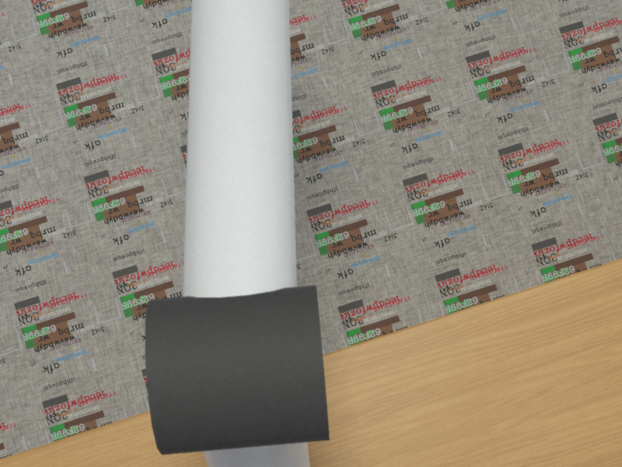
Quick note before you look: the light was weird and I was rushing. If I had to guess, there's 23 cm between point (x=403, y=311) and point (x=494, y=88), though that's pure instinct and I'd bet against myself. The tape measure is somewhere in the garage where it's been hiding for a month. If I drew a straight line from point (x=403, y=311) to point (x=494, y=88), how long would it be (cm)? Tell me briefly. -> roughly 40.1 cm
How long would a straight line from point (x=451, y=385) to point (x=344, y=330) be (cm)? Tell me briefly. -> It's about 88.8 cm.
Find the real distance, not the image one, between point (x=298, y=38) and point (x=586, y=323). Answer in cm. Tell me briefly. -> About 107.1 cm, straight-line.
